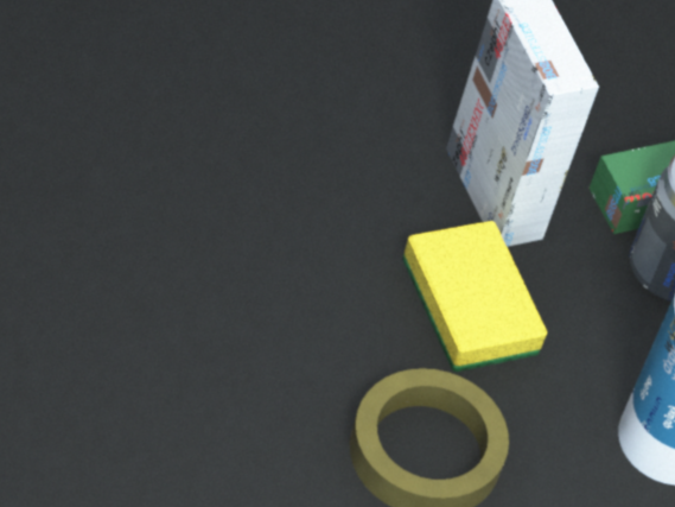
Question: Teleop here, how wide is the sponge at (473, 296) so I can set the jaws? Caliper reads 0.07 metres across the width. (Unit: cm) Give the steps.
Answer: Actual span = 7.0 cm (from the question)
So the width is 7.0 cm.
